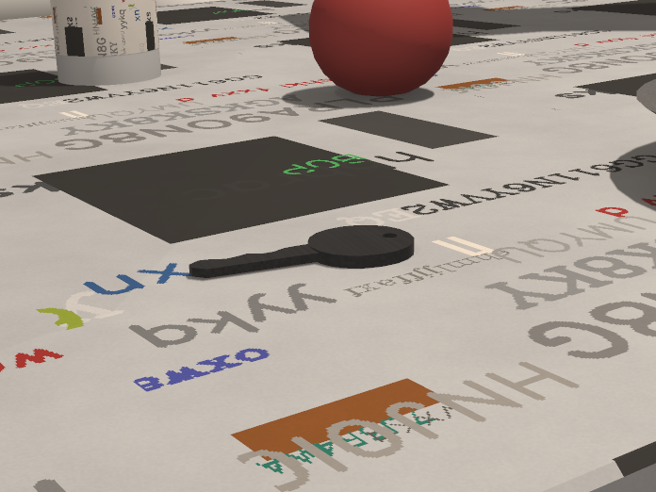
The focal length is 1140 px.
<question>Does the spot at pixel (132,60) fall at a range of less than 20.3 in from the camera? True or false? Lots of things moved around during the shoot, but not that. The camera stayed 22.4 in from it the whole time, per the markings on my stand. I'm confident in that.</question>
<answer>False.</answer>
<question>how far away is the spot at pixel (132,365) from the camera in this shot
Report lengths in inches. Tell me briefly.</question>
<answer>The distance from the camera to the spot at pixel (132,365) is 8.7 in.</answer>
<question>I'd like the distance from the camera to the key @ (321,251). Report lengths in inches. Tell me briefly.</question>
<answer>Seen from the camera, the key @ (321,251) lies at a depth of 10.9 in.</answer>
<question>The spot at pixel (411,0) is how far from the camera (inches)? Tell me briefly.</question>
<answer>Measured from the camera, the spot at pixel (411,0) is 18.7 in away.</answer>
